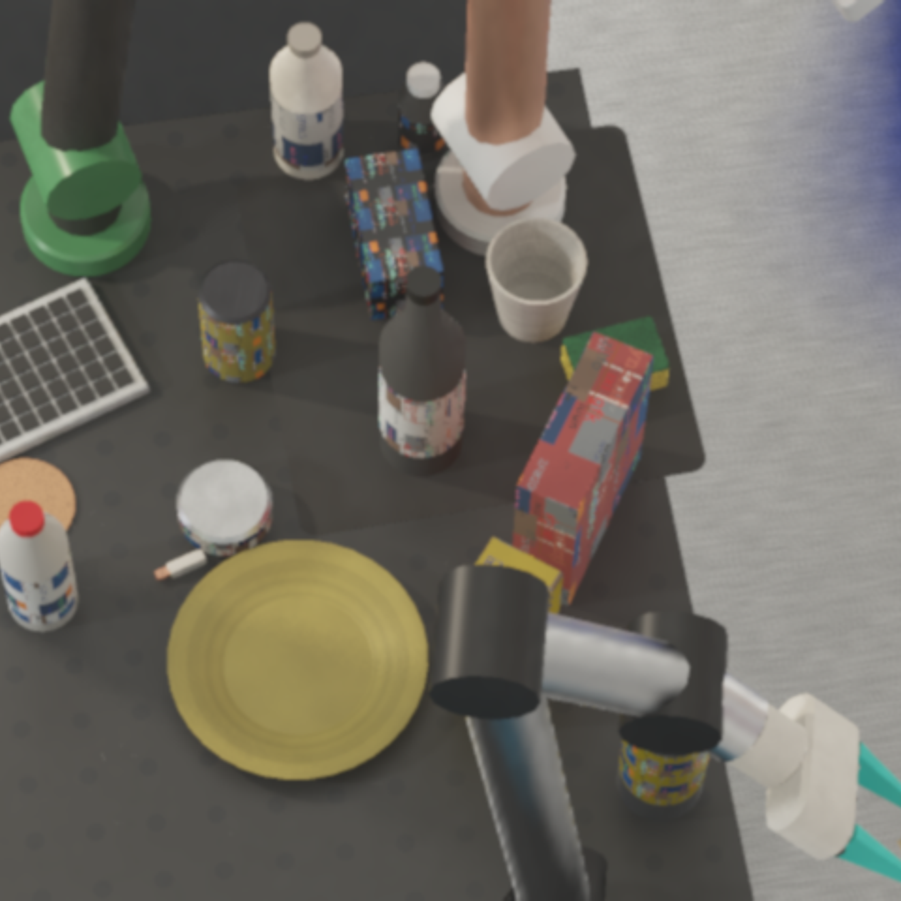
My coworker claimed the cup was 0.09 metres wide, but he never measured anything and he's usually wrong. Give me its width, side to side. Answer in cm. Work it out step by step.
Depth: about 342.8 cm
Opposite edges: (490, 279), (580, 279)
Apparent size = 580 - 490 = 90 px
Focal length: about 3690 px
Actual size = depth * apparent size / focal length = 342.8 * 90 / 3690 = 8.4 cm
